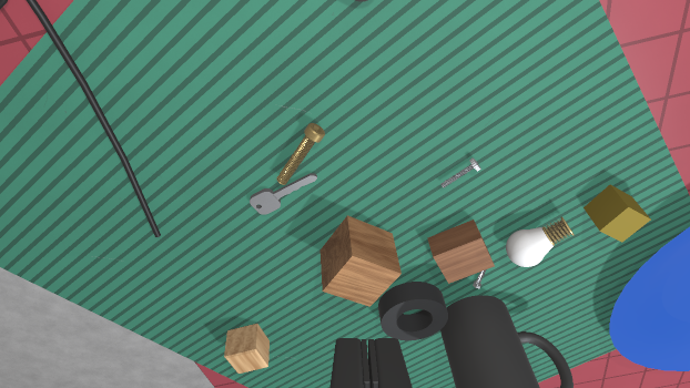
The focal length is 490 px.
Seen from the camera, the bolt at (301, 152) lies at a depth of 31.7 centimeters.
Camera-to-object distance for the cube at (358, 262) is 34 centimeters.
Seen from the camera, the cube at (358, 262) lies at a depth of 34 centimeters.
